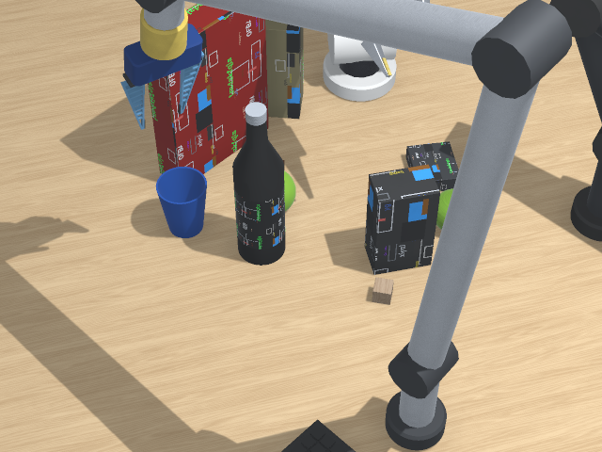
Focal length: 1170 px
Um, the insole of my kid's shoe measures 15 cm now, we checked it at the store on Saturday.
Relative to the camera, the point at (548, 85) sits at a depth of 210 cm.
